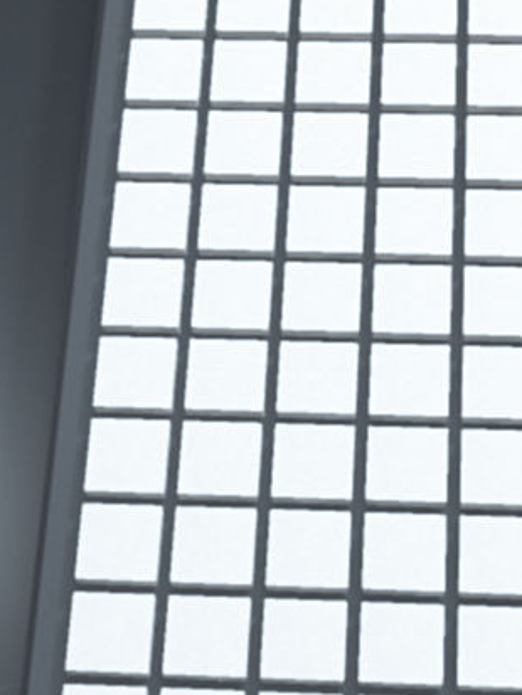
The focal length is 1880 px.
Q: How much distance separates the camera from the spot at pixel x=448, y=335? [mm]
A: Around 393mm.
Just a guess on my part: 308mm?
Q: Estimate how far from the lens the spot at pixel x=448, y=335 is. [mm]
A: Around 393mm.
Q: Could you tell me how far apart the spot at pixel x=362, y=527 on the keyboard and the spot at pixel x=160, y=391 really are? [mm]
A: Around 51mm.
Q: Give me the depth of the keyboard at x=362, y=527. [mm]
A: Around 376mm.
